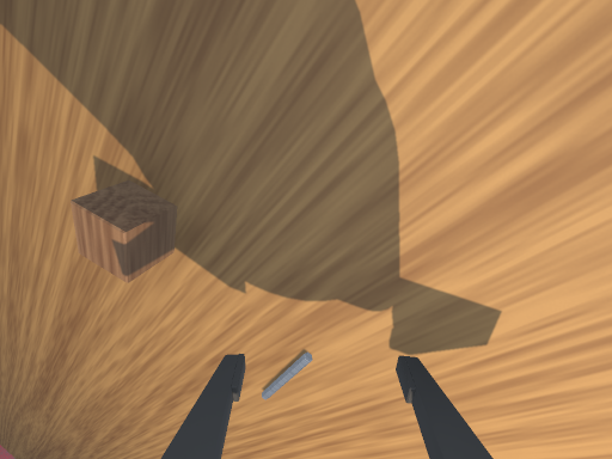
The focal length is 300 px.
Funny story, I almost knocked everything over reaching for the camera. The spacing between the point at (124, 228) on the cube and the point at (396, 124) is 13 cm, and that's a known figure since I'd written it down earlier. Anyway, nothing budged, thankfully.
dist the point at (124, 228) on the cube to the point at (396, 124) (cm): 13
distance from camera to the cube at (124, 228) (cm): 14.6
